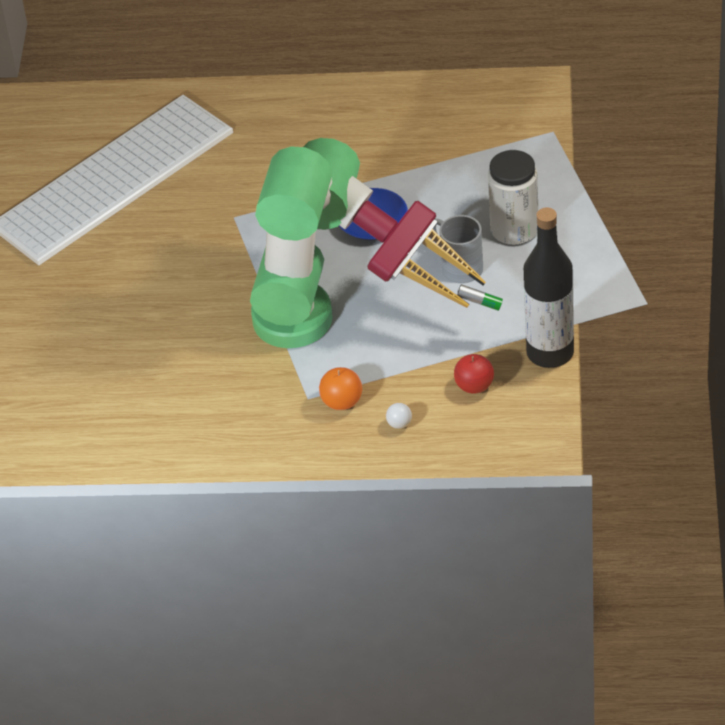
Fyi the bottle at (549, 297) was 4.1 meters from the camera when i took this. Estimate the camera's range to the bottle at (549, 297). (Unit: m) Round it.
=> From what you told me, 4.1 meters.
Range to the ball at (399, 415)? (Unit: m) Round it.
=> The depth is 4.1 meters.
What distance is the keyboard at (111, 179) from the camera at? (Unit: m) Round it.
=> The camera is 4.6 meters from the keyboard at (111, 179).
